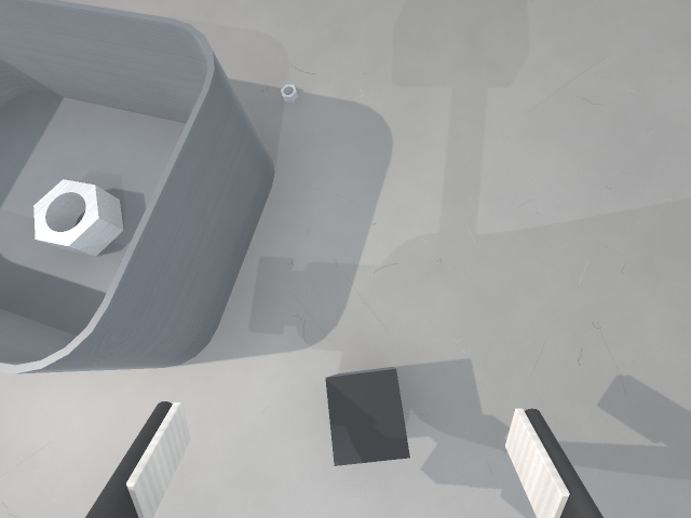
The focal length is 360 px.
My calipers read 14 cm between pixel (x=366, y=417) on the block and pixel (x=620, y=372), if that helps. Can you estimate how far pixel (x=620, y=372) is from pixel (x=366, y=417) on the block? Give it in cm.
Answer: 14 cm
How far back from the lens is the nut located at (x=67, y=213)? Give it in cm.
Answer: 23.5 cm
